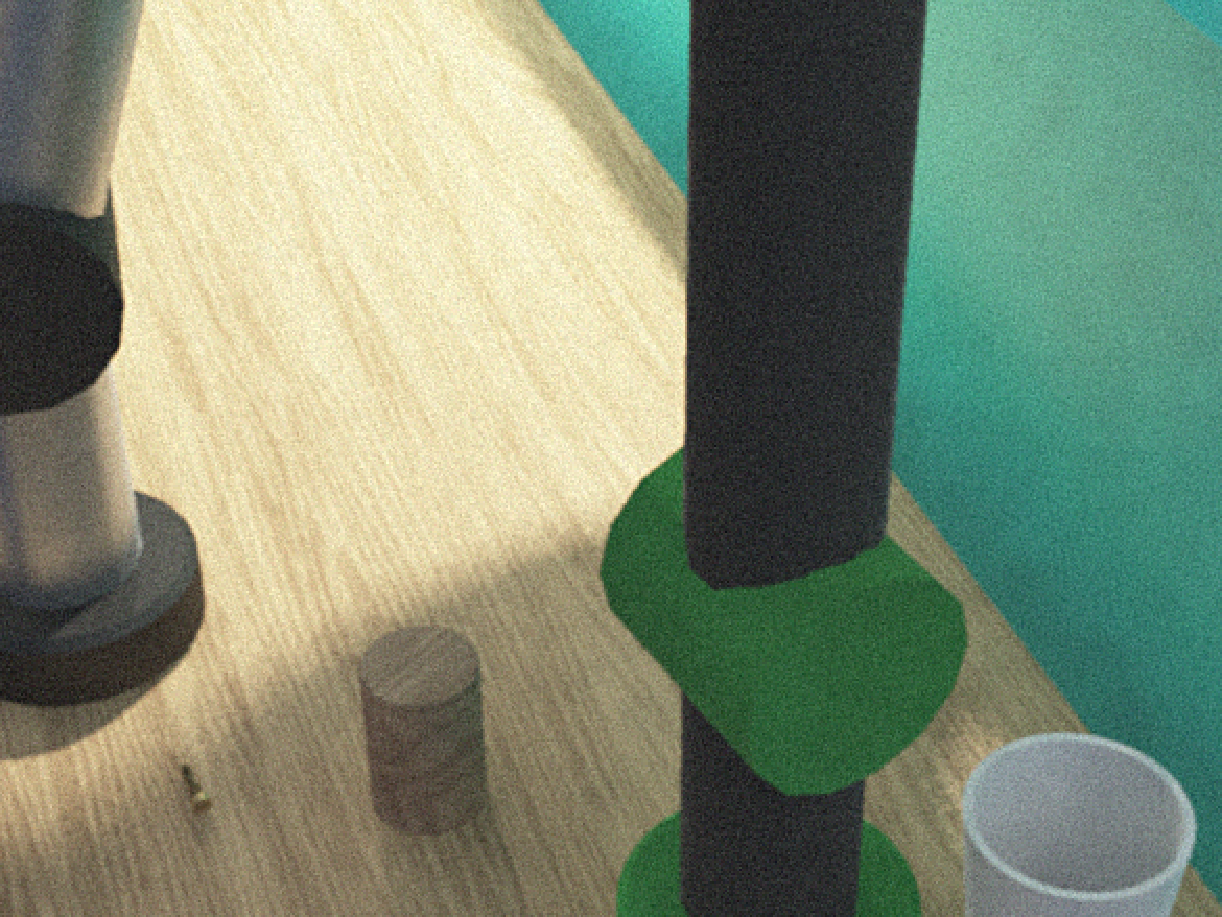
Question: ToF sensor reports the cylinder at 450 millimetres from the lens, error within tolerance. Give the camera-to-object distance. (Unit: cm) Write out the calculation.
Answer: Depth ~ 45.0 cm (from the question)
There's nothing to calculate: the depth is 45.0 cm.
